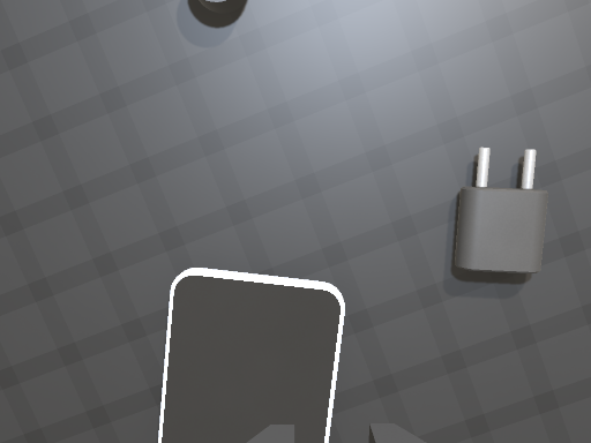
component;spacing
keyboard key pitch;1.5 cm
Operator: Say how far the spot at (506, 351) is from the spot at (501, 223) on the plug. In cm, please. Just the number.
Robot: 6.3
